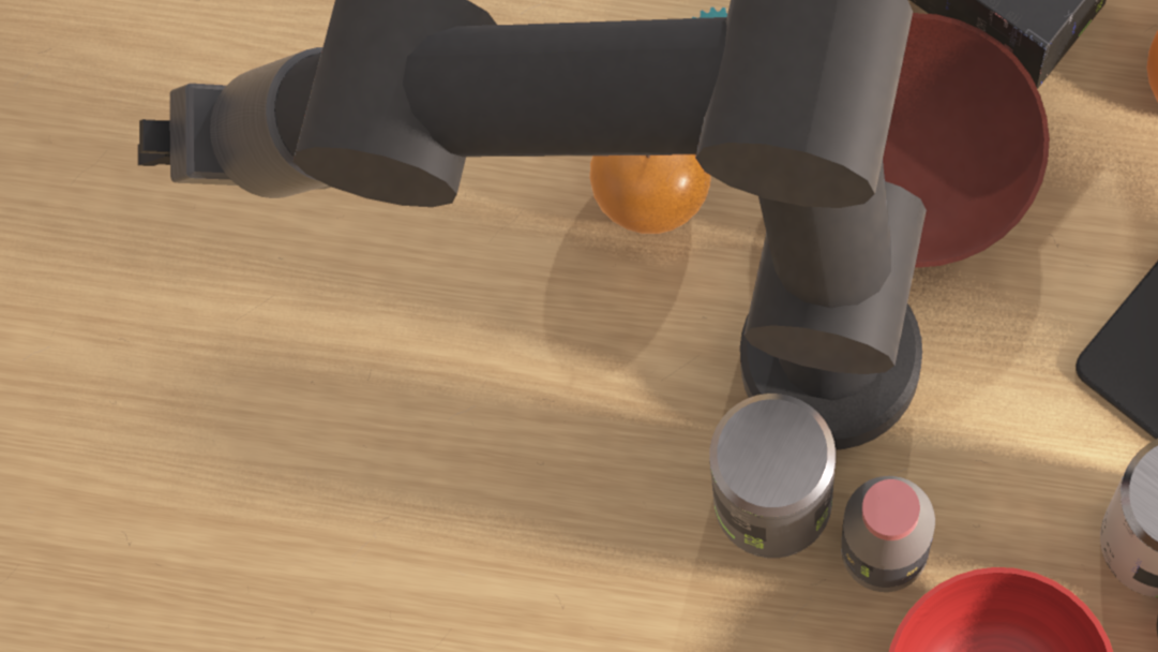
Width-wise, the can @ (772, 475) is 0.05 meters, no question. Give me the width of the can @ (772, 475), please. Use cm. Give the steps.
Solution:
Real size = 5.0 cm (as stated)
Answer: 5.0 cm
